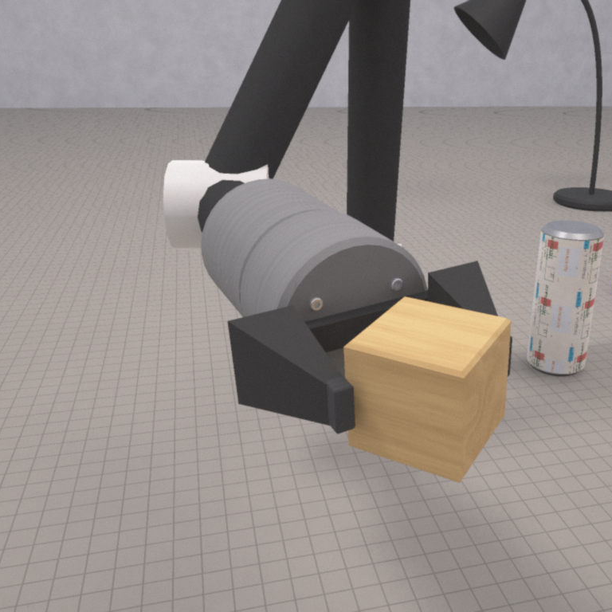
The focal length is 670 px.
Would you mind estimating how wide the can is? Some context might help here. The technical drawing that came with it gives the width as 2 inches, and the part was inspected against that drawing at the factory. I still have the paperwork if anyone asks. It's 2 inches, as stated.
